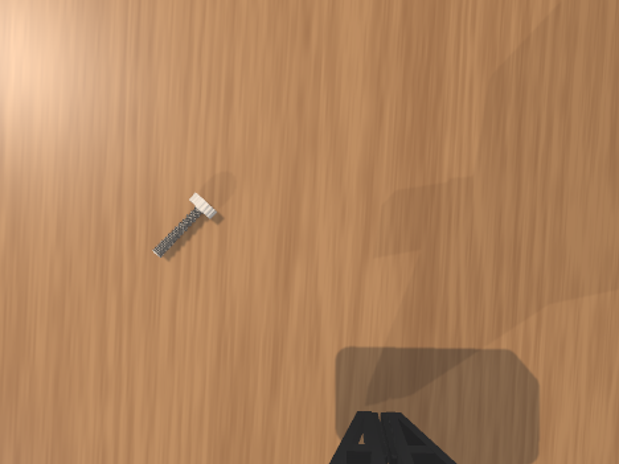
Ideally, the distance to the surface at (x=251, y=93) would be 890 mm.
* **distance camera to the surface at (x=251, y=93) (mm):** 122
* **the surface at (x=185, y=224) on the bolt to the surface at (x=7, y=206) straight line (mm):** 42
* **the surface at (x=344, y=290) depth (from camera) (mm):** 129
